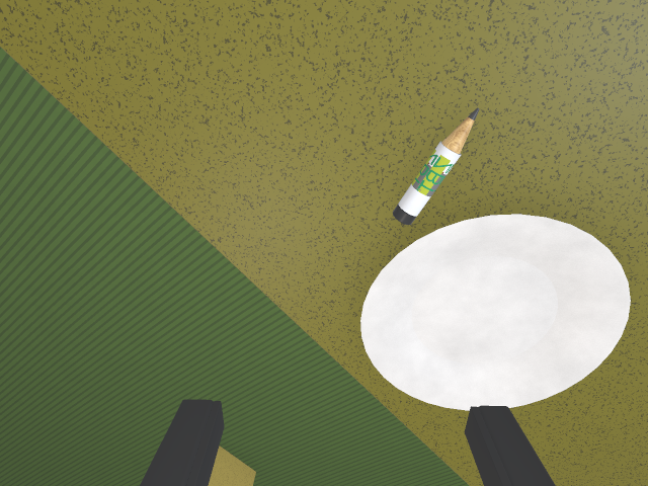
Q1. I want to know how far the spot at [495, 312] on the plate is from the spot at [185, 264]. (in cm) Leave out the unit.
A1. 115.8

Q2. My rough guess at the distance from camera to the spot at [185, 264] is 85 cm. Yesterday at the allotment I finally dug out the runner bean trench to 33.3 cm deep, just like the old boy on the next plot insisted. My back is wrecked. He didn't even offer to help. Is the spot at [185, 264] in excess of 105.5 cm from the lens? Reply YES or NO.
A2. YES

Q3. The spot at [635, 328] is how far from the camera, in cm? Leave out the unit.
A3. 36.6

